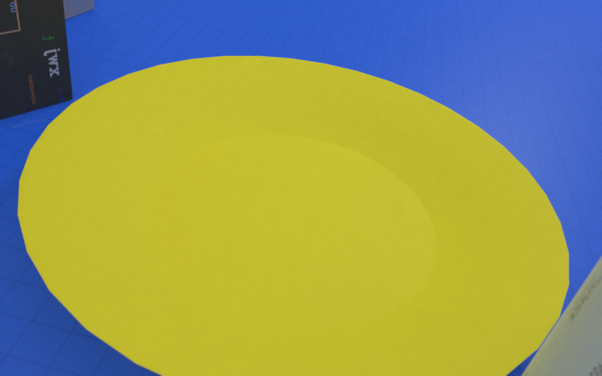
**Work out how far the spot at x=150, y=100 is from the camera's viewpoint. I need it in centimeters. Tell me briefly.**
I'd estimate 27.3 cm.

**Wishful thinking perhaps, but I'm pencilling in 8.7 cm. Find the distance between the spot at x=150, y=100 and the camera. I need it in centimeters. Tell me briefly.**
I'd say 27.3 cm.

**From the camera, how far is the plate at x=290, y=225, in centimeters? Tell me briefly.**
Around 23.9 cm.

